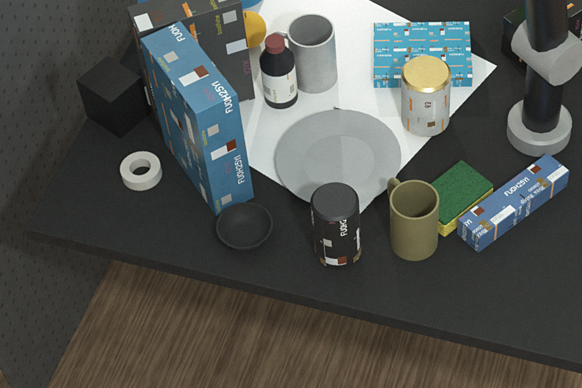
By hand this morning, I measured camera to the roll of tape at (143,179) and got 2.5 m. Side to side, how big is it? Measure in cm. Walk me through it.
Depth ≈ 250.0 cm (given)
Edges: (121, 175), (160, 166)
Span in pixels = √((160 - 121)² + (175 - 166)²) = 40 px
Focal length ≈ 1230 px
True span = depth × span in pixels / focal length = 250.0 × 40 / 1230 = 8.1 cm
